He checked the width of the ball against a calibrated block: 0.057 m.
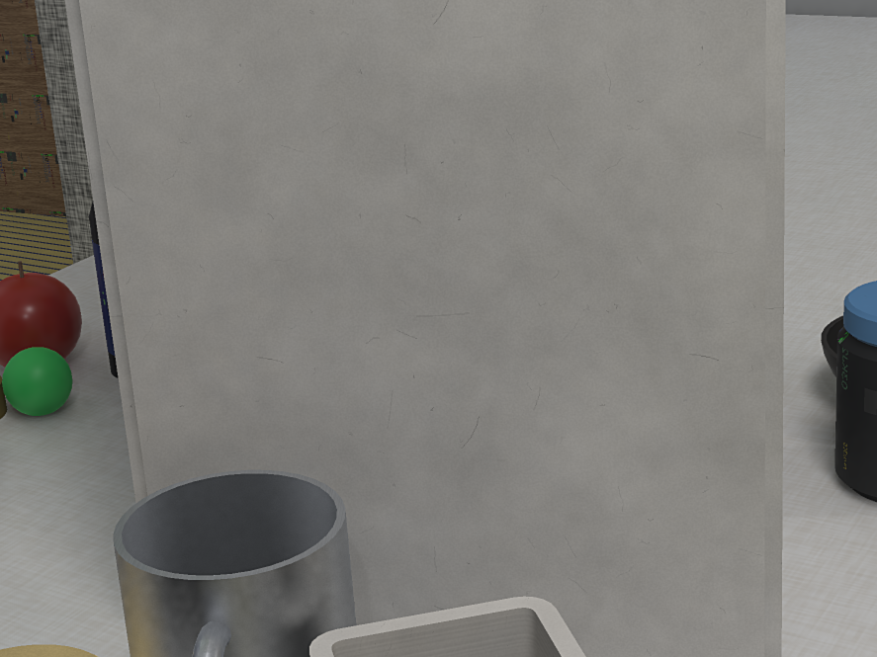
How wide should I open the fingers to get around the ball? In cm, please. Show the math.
Physical size ≈ 5.7 cm (from the question)
Answer: 5.7 cm
